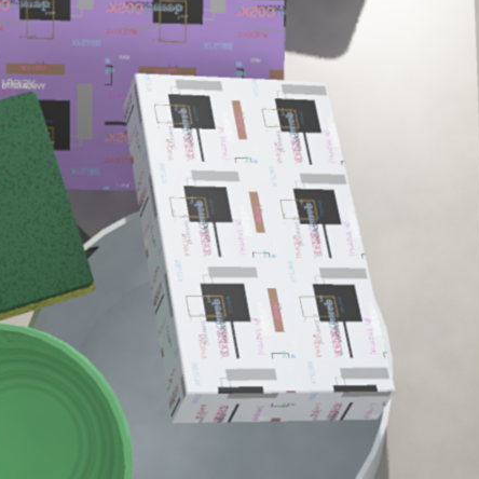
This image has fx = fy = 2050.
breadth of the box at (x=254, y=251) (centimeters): 11.3
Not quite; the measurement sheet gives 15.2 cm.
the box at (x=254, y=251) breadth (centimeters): 15.2
